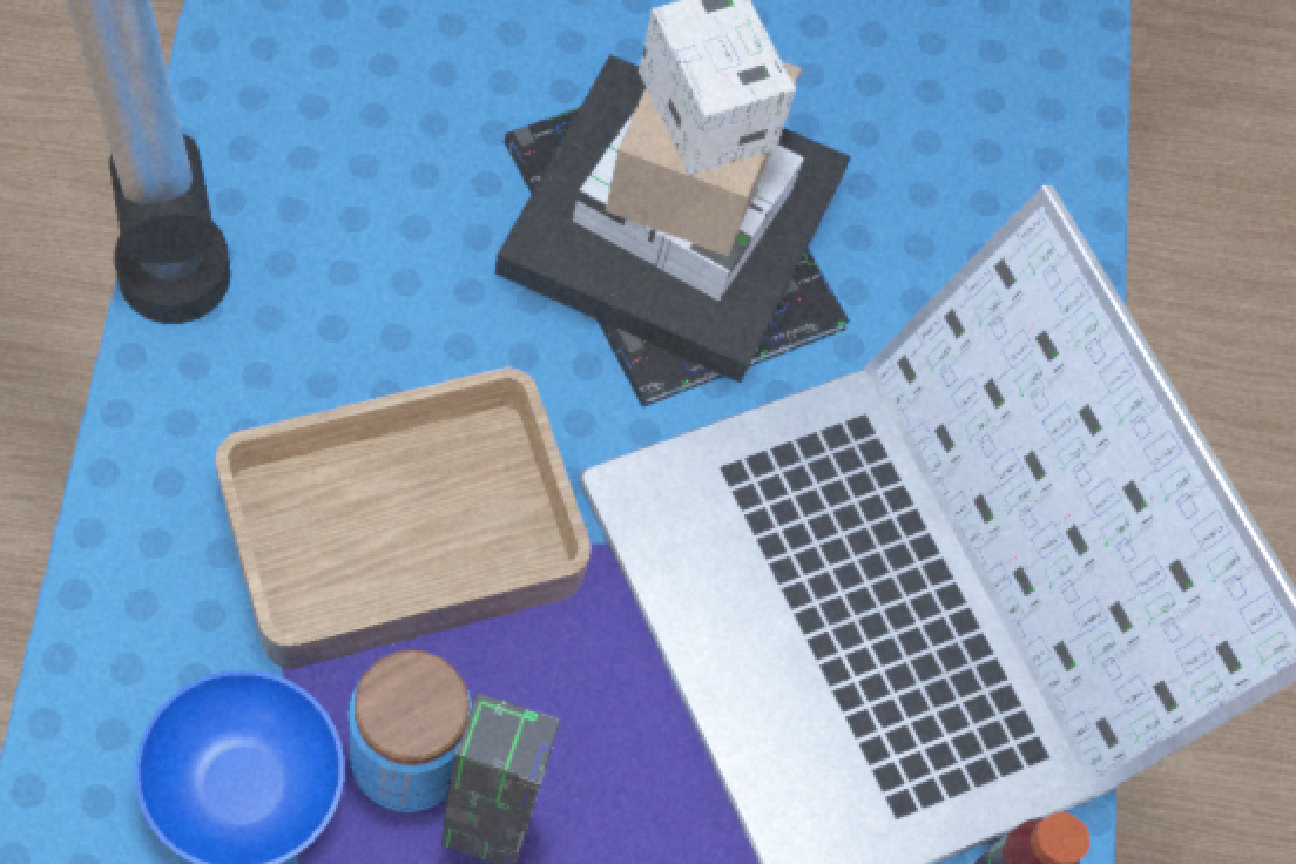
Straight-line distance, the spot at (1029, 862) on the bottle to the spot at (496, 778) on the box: 333 millimetres.
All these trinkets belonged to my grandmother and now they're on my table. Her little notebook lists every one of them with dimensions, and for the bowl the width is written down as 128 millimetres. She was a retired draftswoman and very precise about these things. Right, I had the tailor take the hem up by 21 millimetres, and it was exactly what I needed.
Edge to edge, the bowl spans 128 millimetres.
